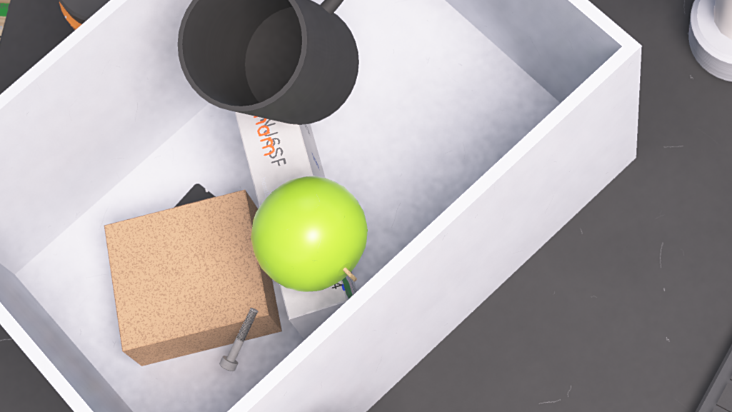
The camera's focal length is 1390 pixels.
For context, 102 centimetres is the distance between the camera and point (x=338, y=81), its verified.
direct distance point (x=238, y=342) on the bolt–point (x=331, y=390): 11 centimetres
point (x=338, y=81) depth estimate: 102 centimetres
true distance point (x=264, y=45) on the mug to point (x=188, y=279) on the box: 19 centimetres
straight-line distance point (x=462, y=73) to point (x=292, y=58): 18 centimetres
